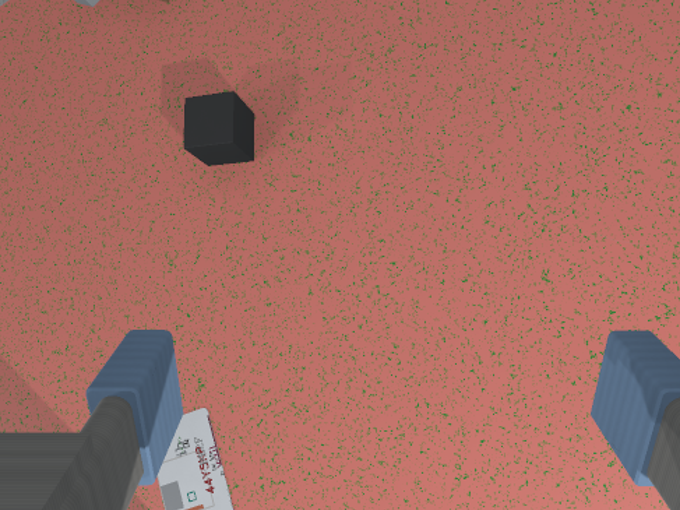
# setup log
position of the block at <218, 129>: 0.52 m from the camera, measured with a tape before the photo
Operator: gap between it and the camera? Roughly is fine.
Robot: 0.52 m.
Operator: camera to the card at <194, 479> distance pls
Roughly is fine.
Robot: Approximately 0.51 m.
